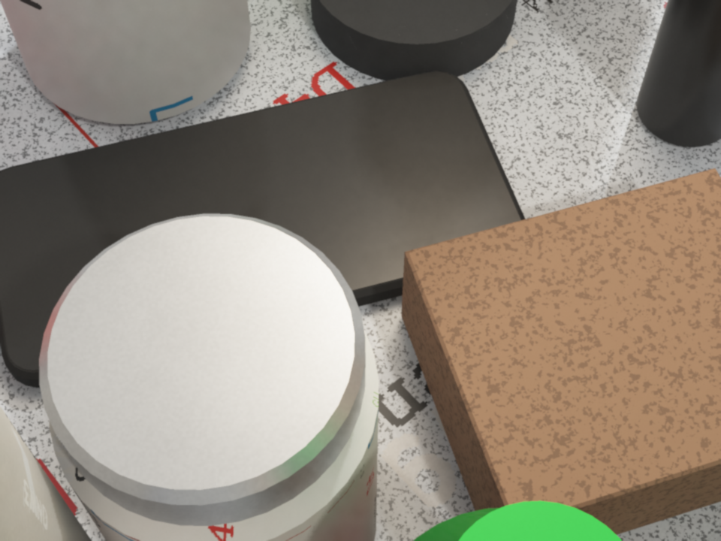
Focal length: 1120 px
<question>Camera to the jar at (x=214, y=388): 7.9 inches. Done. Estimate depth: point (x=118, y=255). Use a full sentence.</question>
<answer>The camera is separated from point (x=118, y=255) by 8.5 inches.</answer>
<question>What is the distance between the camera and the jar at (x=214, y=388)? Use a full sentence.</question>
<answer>The range from the camera to the jar at (x=214, y=388) is 7.9 inches.</answer>
